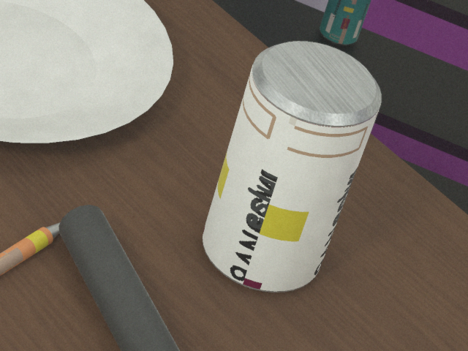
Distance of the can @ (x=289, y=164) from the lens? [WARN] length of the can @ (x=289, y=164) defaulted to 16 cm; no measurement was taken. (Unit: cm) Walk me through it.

True size ≈ 13.3 cm
Edges: (242, 284), (330, 47)
Size in pixels = sqrt((330 - 242)^2 + (284 - 47)^2) = 253 px
Focal length ≈ 1470 px
Depth = focal length * true size / size in pixels = 1470 * 13.3 / 253 = 77.3 cm
